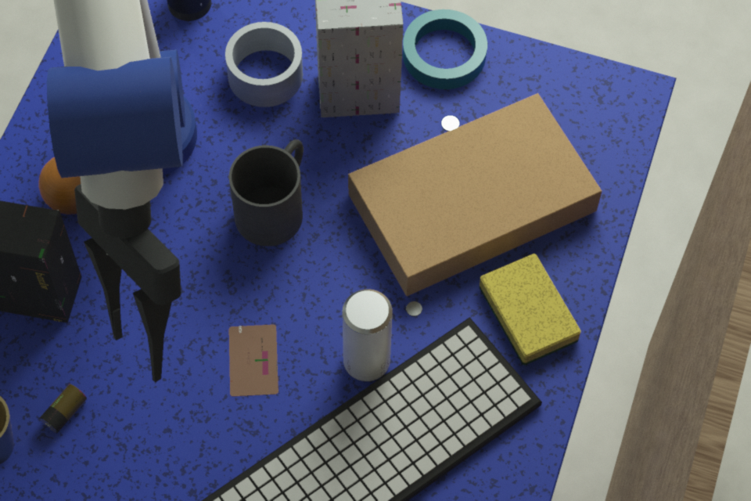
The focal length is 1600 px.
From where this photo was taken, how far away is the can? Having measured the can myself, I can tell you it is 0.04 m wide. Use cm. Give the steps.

Physical span = 4.0 cm (from the question)
Endpoints: (343, 335), (390, 335)
Span in the image = 390 − 343 = 47 px
Depth = focal length × physical span / span in the image = 1600 × 4.0 / 47 = 136.2 cm
